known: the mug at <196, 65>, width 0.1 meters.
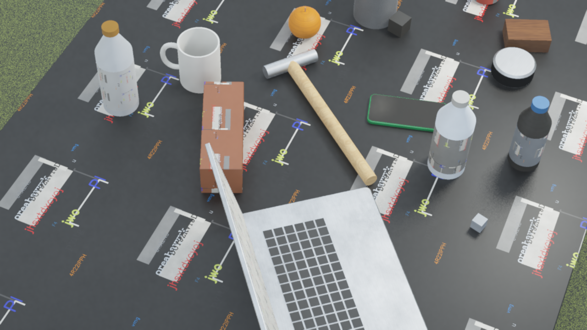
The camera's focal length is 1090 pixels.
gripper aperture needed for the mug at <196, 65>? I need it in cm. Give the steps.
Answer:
True size ≈ 10.0 cm (as stated)
There's nothing to calculate: the width is 10.0 cm.
